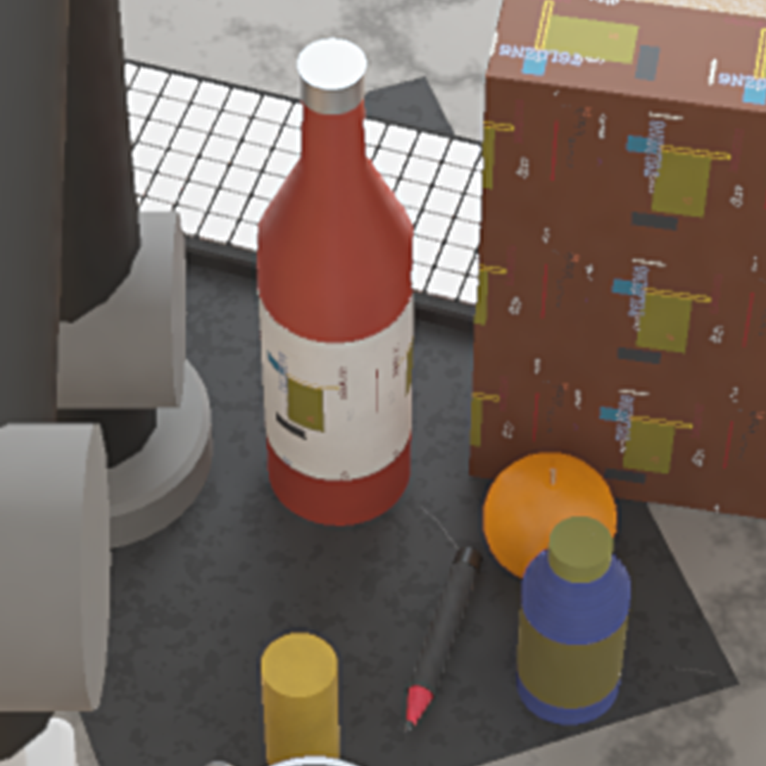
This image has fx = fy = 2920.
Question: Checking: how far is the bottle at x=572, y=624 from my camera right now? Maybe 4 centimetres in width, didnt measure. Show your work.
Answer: Real span ≈ 5.0 cm
Endpoints: (522, 616), (626, 624)
Span in the image = √((626 − 522)² + (624 − 616)²) = 104 px
Depth = focal length × real span / span in the image = 2920 × 5.0 / 104 = 140.4 cm
